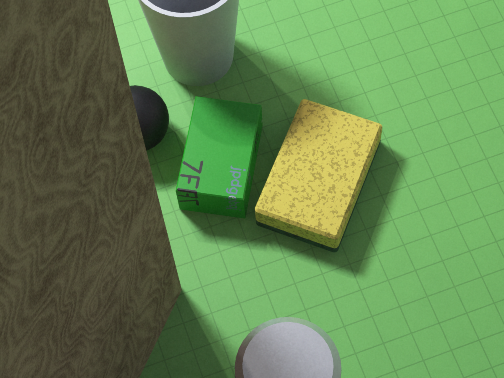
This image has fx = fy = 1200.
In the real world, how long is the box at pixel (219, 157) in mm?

73 mm

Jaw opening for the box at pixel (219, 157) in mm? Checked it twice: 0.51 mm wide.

Roughly 46 mm. The 0.51 mm figure must have the wrong number or unit.

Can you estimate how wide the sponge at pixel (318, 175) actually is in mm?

57 mm

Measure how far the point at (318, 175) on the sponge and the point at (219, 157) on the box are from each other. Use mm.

63 mm

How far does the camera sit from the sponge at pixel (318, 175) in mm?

756 mm

